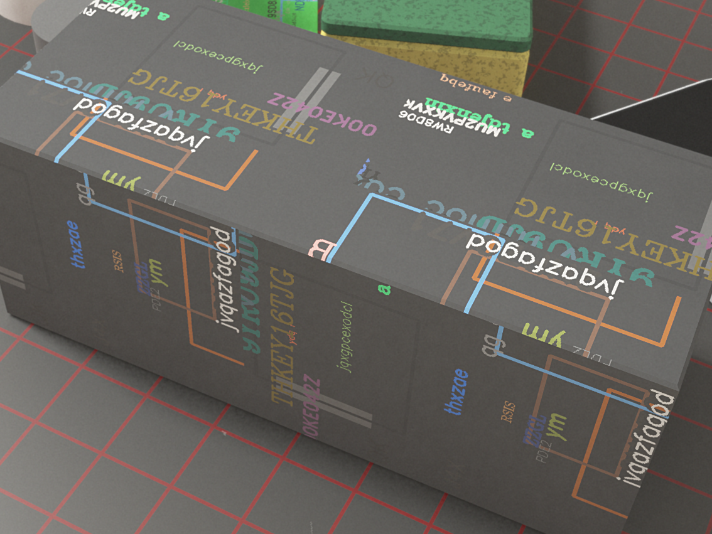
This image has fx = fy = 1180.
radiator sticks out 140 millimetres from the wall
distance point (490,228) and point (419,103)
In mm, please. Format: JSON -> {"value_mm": 45}
